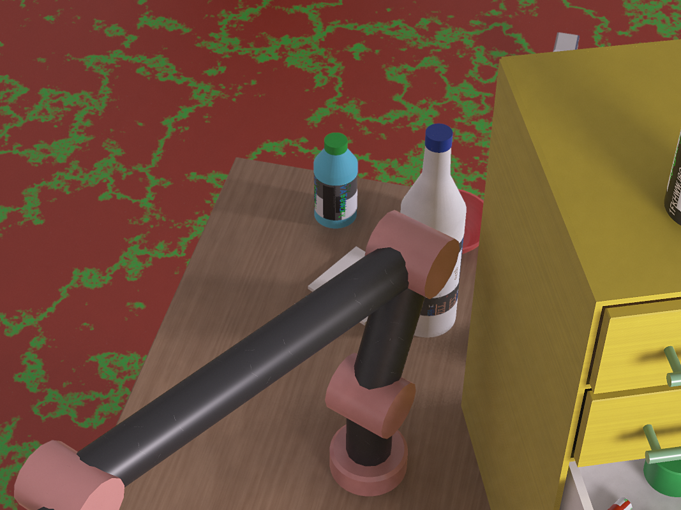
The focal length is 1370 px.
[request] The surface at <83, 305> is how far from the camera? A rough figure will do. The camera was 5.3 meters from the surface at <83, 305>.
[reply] 5.3 meters.
